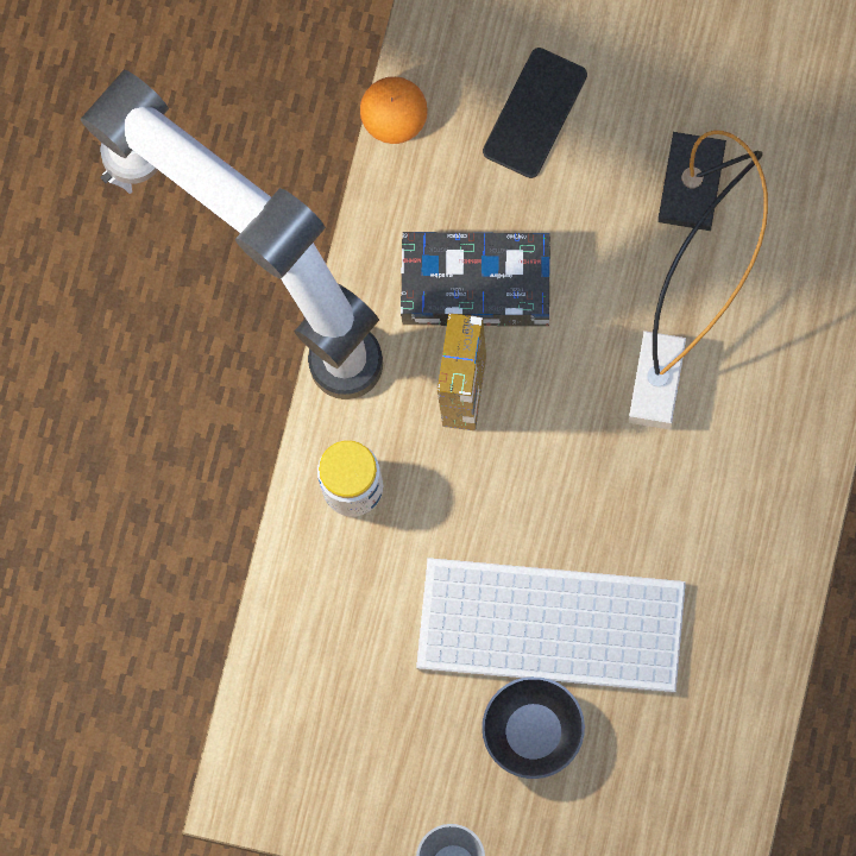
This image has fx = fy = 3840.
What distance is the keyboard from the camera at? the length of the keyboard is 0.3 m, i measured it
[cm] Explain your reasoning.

Actual size = 30.0 cm (from the question)
Edges: (422, 613), (680, 637)
Apparent size = √((680 − 422)² + (637 − 613)²) = 259 px
Depth = focal length × actual size / apparent size = 3840 × 30.0 / 259 = 444.8 cm
